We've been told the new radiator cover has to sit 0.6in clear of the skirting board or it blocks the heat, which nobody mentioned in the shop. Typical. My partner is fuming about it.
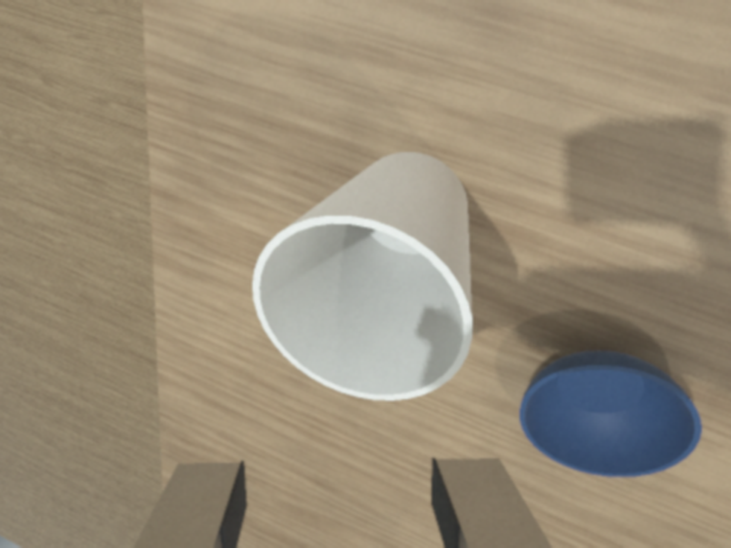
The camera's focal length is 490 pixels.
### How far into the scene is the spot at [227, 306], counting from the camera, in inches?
14.4

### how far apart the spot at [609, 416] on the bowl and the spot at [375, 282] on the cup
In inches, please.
6.7

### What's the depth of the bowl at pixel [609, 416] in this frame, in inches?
12.3

